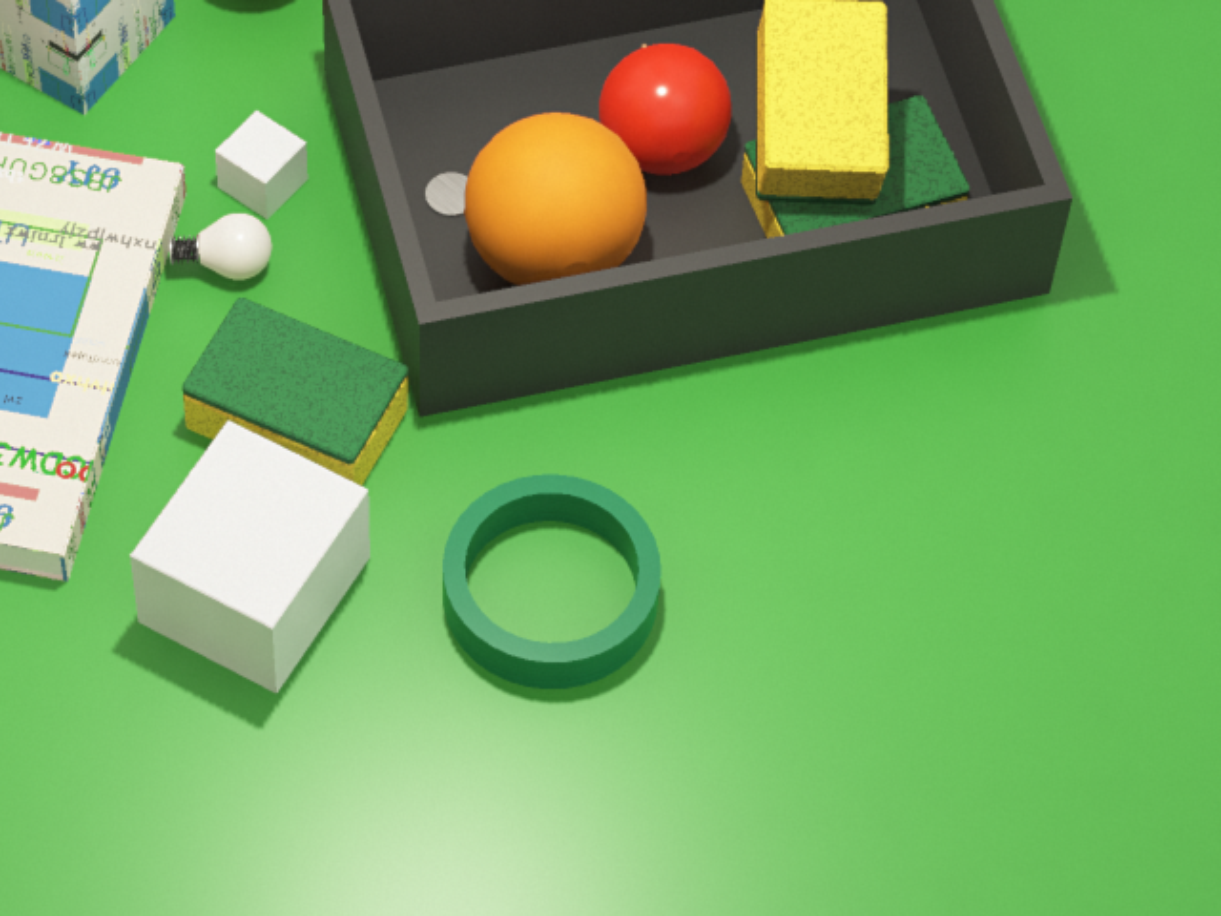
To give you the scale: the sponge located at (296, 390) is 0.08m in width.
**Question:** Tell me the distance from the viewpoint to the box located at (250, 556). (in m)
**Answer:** 2.26

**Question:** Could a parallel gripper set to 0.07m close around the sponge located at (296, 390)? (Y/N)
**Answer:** N

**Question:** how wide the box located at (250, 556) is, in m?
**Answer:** 0.12

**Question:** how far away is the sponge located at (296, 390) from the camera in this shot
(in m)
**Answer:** 2.37

